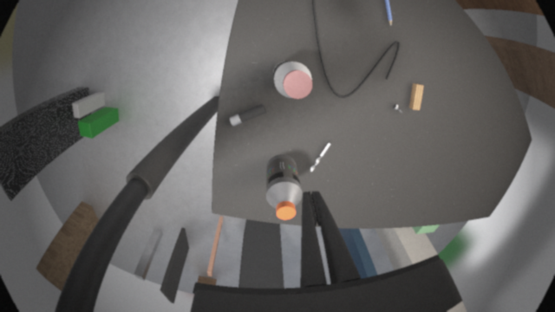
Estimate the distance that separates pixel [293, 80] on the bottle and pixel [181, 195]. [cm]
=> 168.3 cm
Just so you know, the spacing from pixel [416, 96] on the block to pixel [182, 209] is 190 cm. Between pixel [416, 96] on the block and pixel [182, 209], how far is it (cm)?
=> 190 cm
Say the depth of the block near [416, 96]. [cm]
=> 30.7 cm
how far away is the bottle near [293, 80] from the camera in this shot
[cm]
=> 17.9 cm
